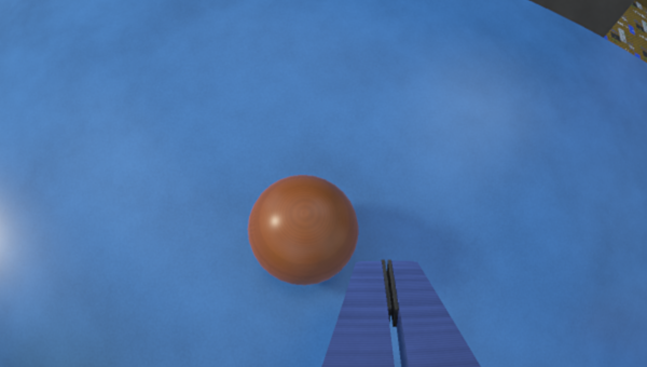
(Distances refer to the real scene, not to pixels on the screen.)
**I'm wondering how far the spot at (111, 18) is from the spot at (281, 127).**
Approximately 129 millimetres.

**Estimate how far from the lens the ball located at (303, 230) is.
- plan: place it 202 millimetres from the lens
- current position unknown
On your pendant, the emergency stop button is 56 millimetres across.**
Approximately 126 millimetres.

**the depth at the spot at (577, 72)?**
Approximately 217 millimetres.

